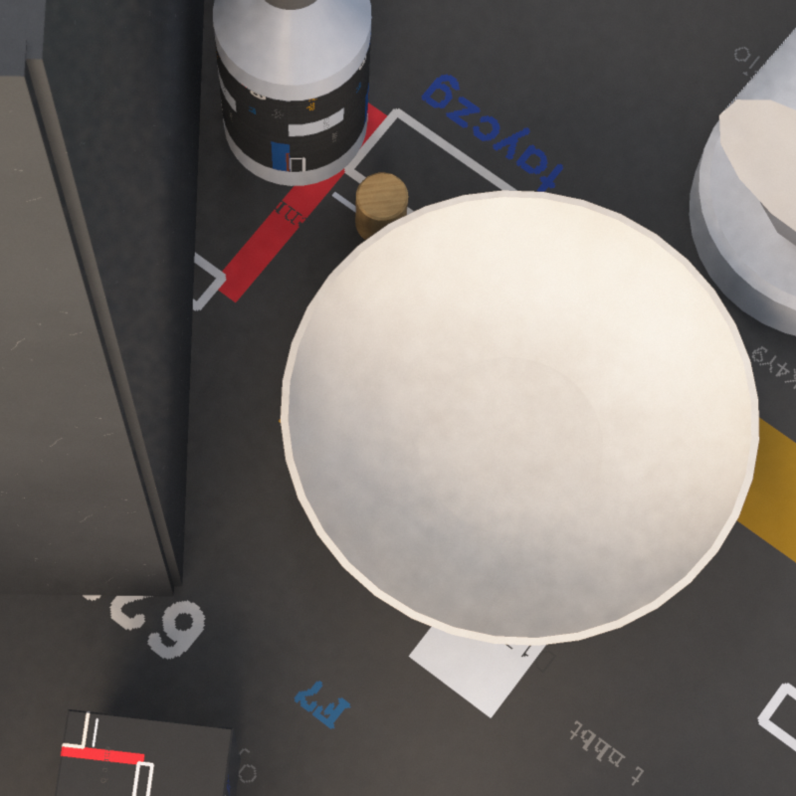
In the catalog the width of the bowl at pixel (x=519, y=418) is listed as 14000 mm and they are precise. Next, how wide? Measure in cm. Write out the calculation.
14000 mm can't be right, so I'll go by the picture.
Depth ≈ 89.8 cm
Edge pixels: (281, 418), (757, 418)
Apparent size = 757 − 281 = 476 px
Focal length ≈ 2210 px
Actual size = depth × apparent size / focal length = 89.8 × 476 / 2210 = 19.3 cm
